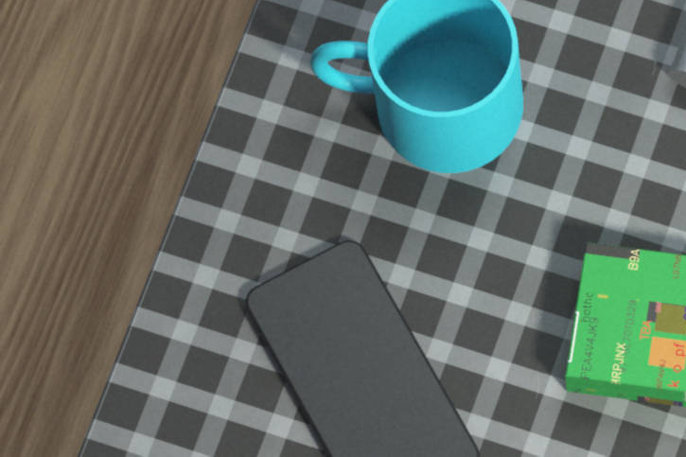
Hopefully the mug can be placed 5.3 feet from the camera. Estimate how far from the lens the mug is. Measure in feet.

~10.5 feet

